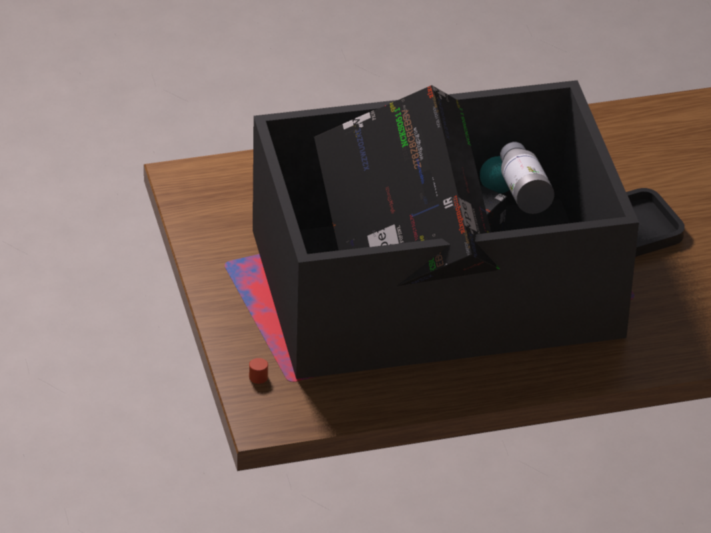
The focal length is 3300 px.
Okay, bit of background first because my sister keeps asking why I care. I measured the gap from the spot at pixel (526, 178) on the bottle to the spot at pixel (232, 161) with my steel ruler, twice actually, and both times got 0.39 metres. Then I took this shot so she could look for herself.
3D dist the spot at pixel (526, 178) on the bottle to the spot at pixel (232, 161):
0.39 metres.
